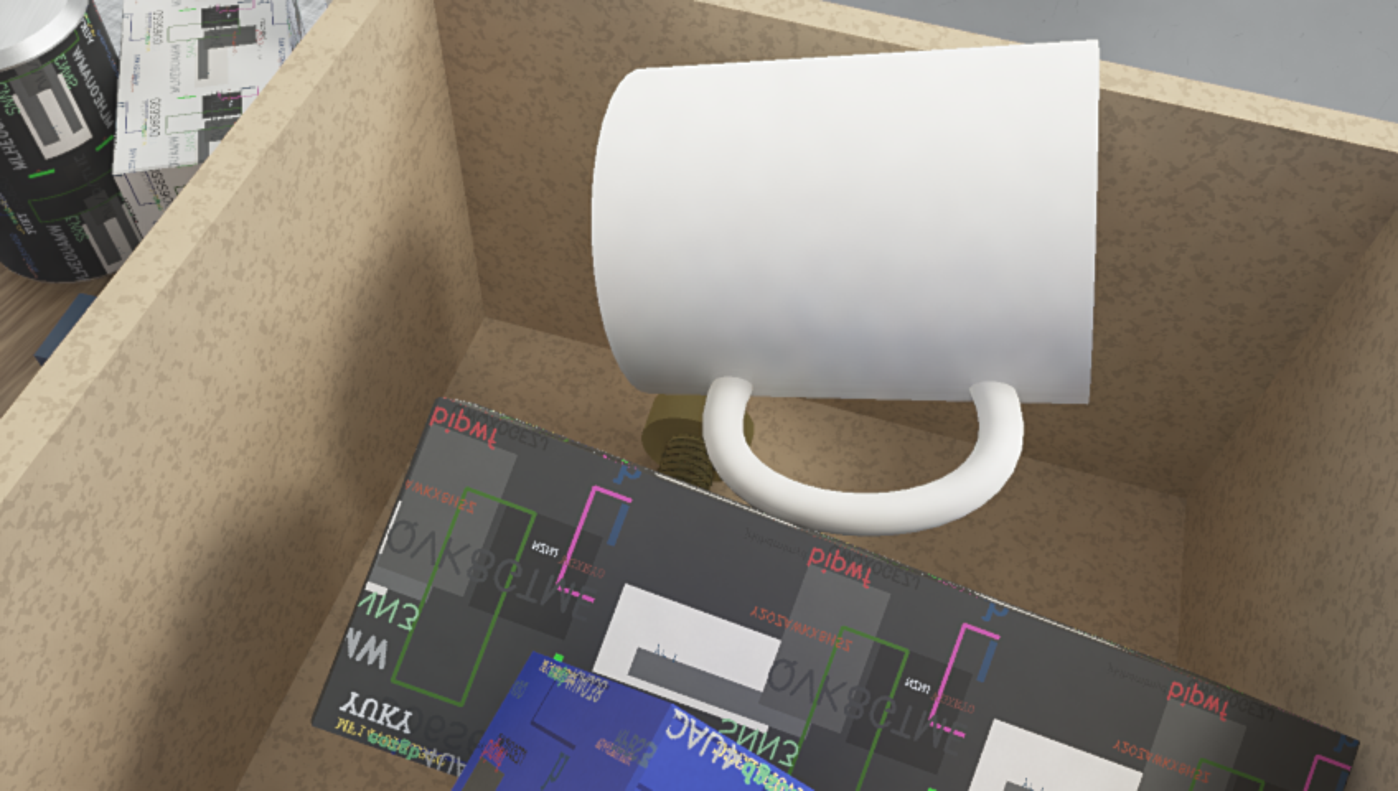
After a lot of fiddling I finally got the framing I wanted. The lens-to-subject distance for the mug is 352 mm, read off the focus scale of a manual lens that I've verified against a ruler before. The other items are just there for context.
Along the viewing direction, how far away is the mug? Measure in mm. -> 352 mm.
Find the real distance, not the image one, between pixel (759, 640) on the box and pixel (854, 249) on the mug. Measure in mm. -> 118 mm.
